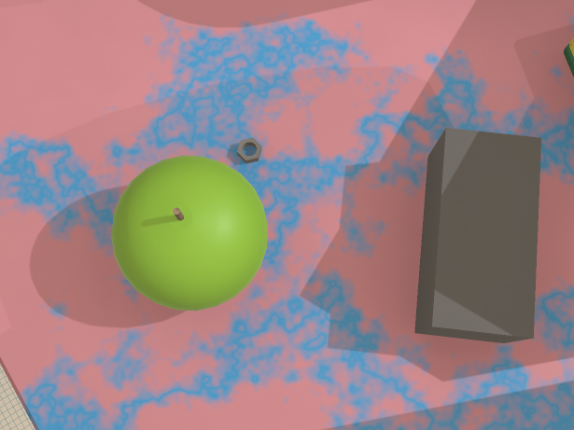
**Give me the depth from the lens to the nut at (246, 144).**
323 mm

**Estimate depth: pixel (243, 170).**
324 mm

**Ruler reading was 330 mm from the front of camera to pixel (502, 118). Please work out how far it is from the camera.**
330 mm

